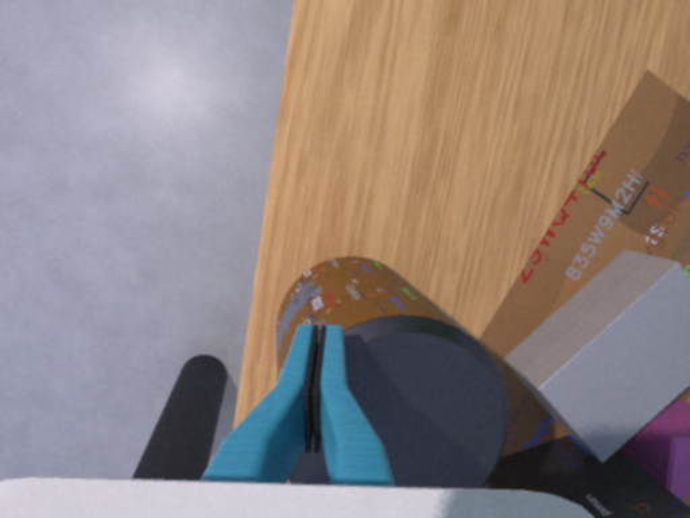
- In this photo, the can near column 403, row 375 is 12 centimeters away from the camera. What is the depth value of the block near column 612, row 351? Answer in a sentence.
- Measured from the camera, the block near column 612, row 351 is 19.3 centimeters away.
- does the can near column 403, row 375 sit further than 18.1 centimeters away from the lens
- Nope
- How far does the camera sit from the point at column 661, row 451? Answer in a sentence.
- Seen from the camera, the point at column 661, row 451 lies at a depth of 21.1 centimeters.
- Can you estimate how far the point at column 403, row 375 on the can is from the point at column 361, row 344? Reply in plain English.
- Straight-line distance, the point at column 403, row 375 on the can to the point at column 361, row 344: 1.3 centimeters.
